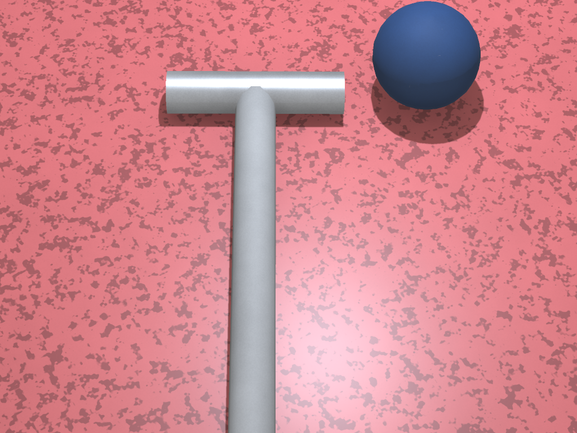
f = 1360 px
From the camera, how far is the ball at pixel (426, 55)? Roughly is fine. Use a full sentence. The ball at pixel (426, 55) has a depth from the camera of 32 in.
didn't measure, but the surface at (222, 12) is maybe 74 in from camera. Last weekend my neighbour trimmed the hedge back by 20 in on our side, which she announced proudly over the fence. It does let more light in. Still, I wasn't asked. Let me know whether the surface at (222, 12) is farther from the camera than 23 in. yes
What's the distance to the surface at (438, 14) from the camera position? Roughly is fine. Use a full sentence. The z-distance from the camera to the surface at (438, 14) is 32 in.
